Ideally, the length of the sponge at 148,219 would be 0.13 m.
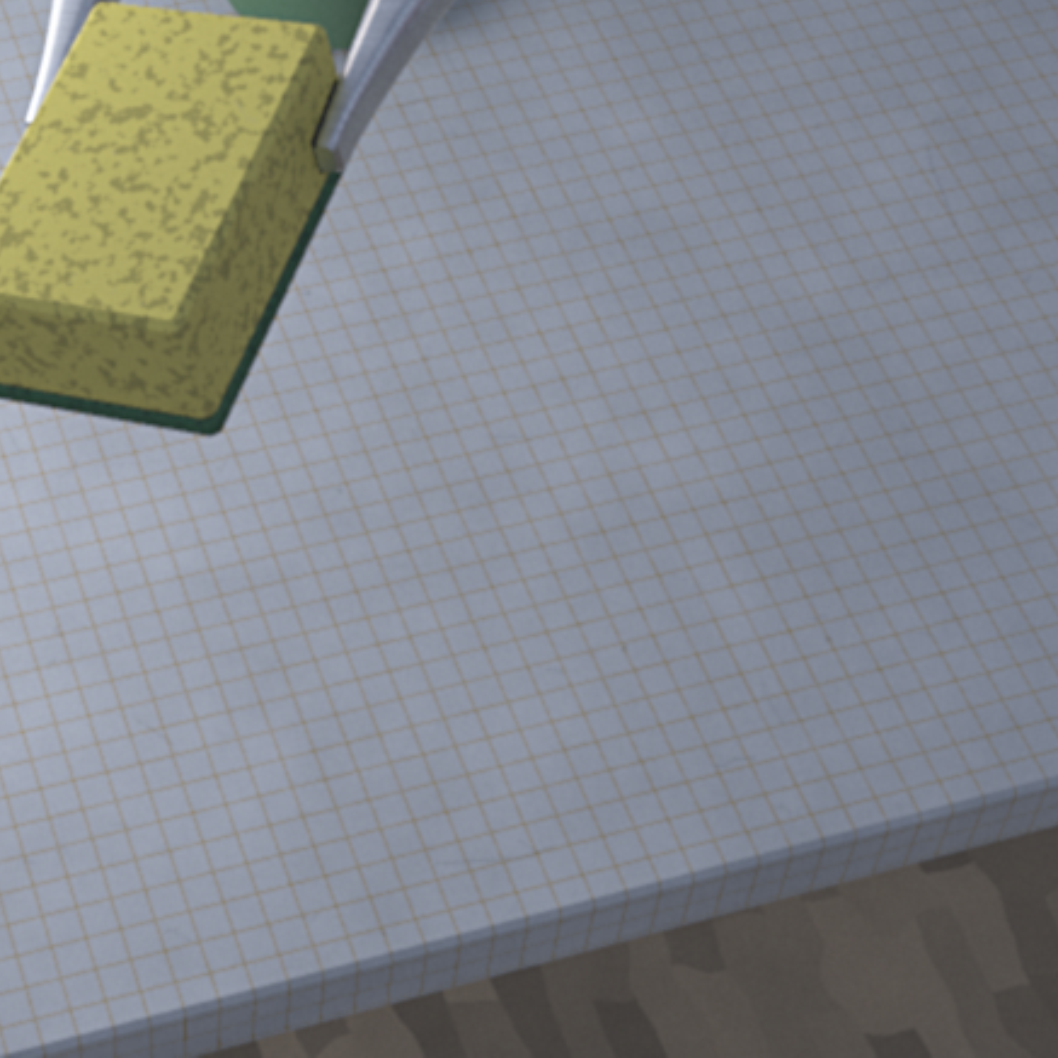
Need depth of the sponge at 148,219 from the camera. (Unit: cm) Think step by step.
True size ~ 10.3 cm
Edges: (58, 408), (241, 18)
Size in the image = sqrt((241 - 58)**2 + (408 - 18)**2) = 431 px
Focal length ~ 3000 px
Depth = focal length * true size / size in the image = 3000 * 10.3 / 431 = 71.7 cm
